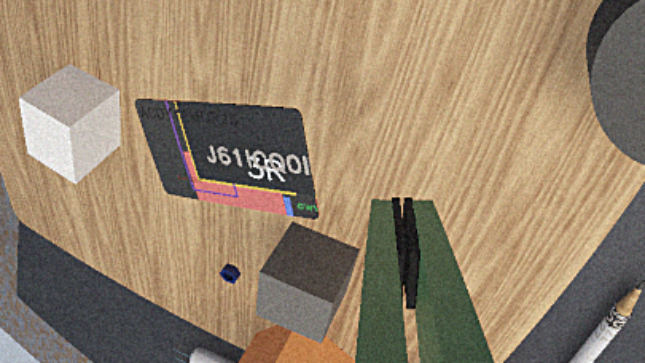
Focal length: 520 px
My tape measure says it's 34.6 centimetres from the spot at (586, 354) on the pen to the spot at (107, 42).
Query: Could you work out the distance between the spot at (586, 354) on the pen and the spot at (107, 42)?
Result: 34.6 centimetres
